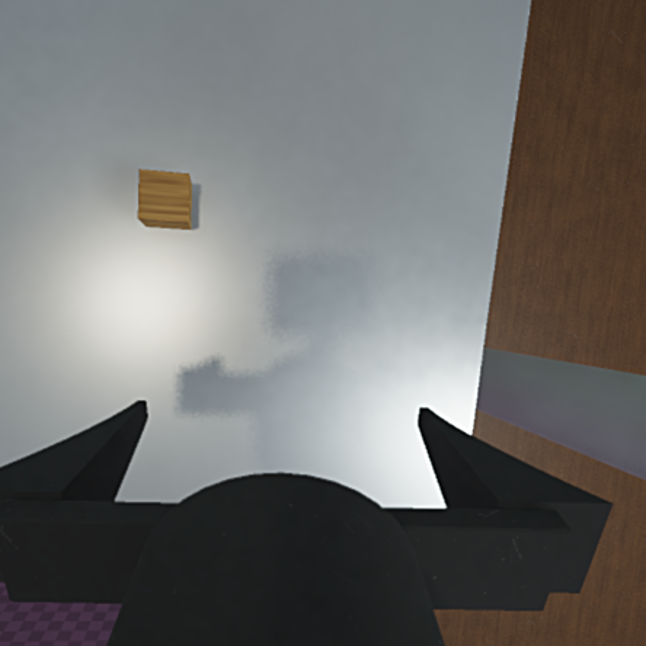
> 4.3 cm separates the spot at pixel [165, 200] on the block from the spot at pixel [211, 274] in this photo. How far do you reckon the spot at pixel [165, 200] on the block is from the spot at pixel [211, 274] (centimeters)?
4.3 cm
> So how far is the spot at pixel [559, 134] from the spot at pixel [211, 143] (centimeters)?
91 cm
